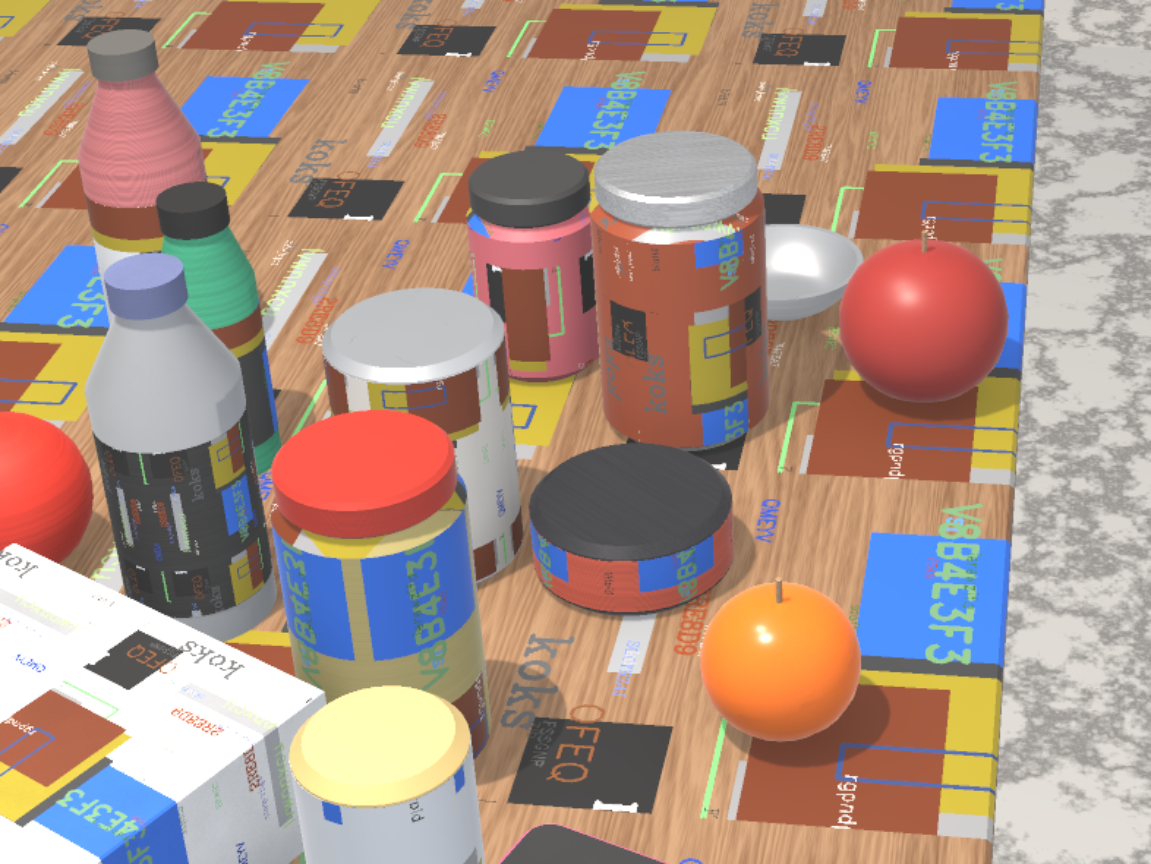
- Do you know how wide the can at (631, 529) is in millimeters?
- It's about 83 mm across.
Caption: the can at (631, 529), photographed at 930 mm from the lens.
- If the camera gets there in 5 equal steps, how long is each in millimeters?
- It works out to 186 mm.
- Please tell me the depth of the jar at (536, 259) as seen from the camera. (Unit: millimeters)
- The camera is 1061 mm from the jar at (536, 259).
